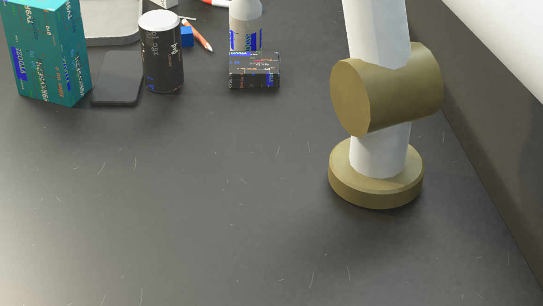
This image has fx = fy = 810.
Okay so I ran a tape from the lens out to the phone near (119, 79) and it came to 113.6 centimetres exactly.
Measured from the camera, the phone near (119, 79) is 113.6 centimetres away.
